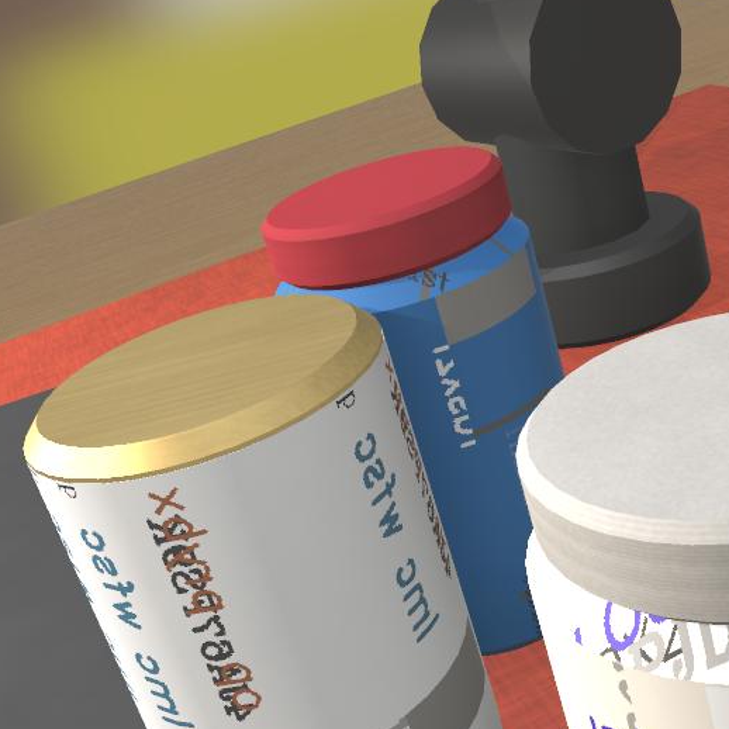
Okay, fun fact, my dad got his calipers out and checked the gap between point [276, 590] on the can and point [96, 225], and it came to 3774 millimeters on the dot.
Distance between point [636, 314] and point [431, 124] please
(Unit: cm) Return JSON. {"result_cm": 350.1}
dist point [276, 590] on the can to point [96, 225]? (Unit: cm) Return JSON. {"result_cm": 377.4}
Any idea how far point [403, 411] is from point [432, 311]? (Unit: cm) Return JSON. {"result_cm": 3}
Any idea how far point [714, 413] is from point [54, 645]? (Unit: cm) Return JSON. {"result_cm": 24.8}
